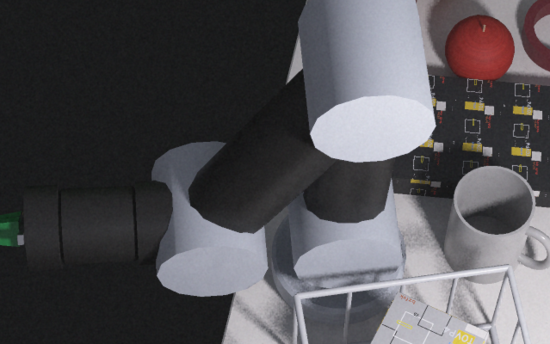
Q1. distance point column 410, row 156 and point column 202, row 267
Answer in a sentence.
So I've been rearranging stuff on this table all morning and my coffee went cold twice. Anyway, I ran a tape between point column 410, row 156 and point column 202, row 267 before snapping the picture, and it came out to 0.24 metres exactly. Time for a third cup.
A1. The vector from point column 410, row 156 to point column 202, row 267 has a length of 0.24 metres.

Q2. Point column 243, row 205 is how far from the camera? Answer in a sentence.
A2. Point column 243, row 205 has a depth from the camera of 1.21 metres.

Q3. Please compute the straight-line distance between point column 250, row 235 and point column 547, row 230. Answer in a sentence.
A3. Measured in 3D, the distance from point column 250, row 235 to point column 547, row 230 is 0.29 metres.

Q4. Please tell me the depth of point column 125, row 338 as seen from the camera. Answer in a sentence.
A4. The distance from the camera to point column 125, row 338 is 2.01 metres.

